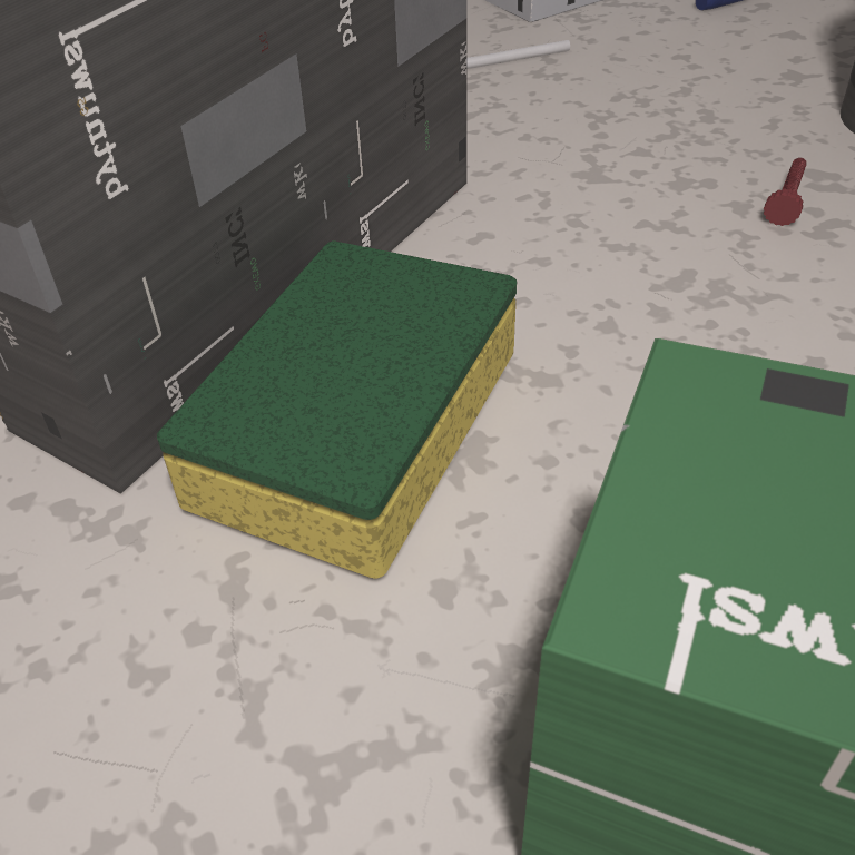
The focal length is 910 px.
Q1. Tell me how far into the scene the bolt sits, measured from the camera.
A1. 313 millimeters

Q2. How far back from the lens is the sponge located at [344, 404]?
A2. 235 millimeters

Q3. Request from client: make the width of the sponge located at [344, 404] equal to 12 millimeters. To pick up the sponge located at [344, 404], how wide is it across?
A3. 68 millimeters

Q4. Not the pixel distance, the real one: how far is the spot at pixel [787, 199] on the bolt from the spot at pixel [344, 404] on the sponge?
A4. 188 millimeters

